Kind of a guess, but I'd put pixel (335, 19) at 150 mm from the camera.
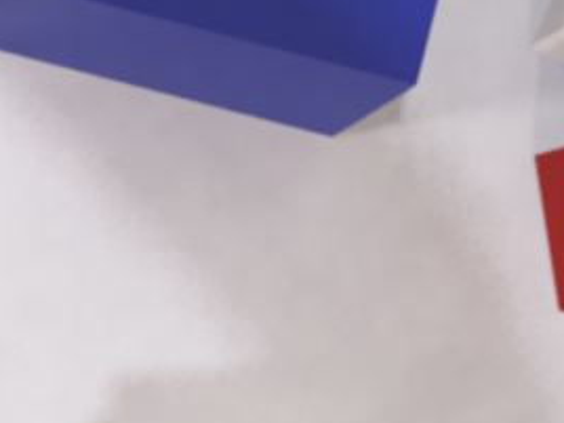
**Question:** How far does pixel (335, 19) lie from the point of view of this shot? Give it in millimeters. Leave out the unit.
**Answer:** 192

